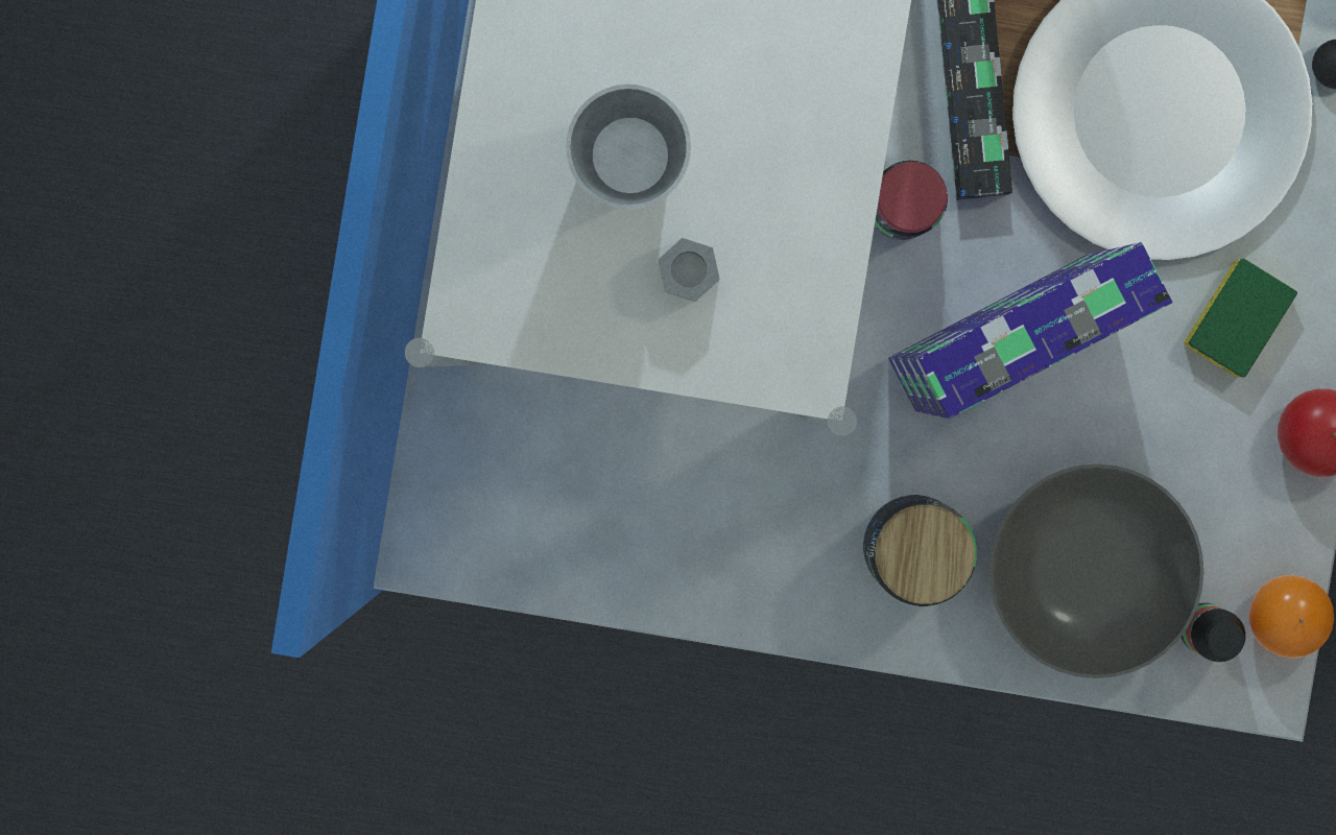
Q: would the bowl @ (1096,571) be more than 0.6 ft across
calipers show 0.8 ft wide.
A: yes
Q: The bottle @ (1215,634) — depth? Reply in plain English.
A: It's 10 ft away.
